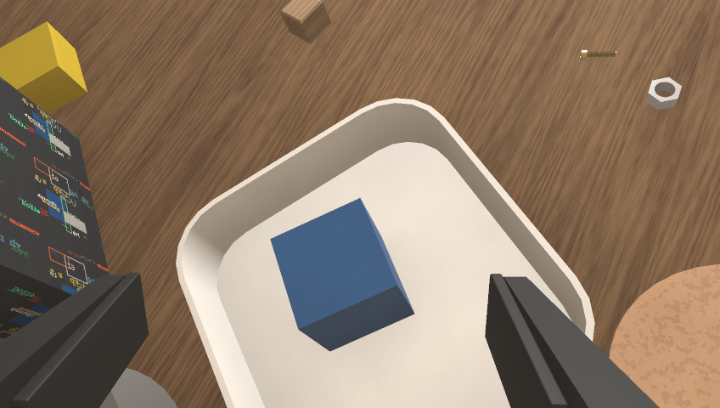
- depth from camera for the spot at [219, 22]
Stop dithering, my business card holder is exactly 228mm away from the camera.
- 369mm
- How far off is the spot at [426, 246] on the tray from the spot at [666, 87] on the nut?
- 138mm
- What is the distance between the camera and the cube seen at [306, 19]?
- 324mm
